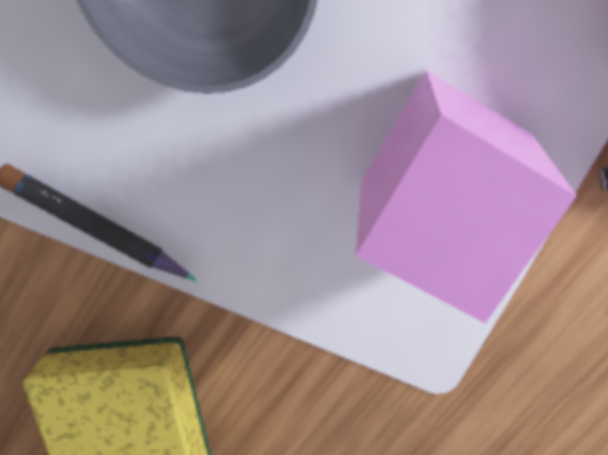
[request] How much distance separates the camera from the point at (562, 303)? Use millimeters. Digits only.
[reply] 377
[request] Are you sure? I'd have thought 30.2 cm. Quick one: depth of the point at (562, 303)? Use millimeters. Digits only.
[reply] 377
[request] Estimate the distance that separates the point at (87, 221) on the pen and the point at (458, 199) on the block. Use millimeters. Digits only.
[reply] 182
